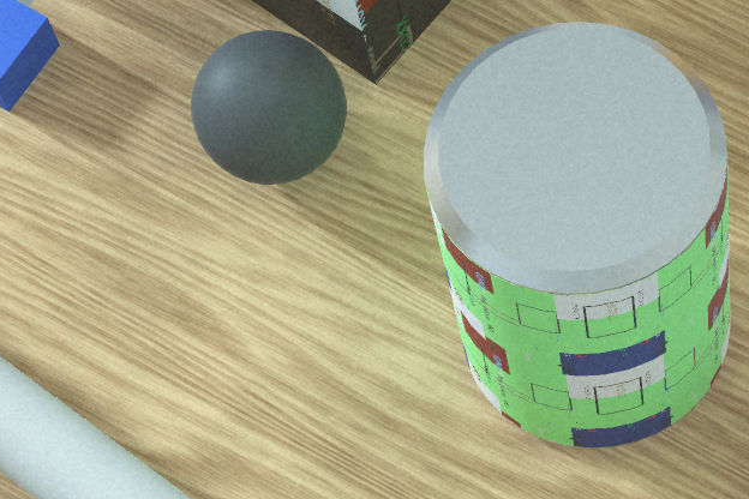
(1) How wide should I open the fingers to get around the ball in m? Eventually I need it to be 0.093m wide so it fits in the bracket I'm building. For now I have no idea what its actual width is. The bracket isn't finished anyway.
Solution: 0.042m
